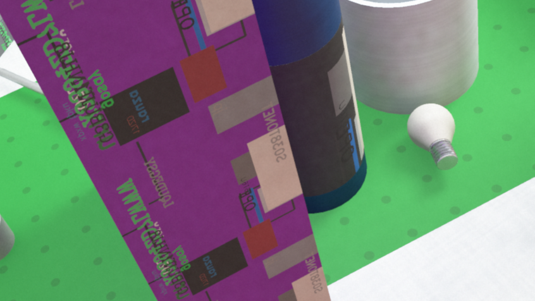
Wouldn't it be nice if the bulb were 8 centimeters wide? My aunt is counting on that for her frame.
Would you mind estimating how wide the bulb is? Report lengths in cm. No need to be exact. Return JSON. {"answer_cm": 2}
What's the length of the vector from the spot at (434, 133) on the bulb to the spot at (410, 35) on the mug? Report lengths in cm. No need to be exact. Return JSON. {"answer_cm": 5}
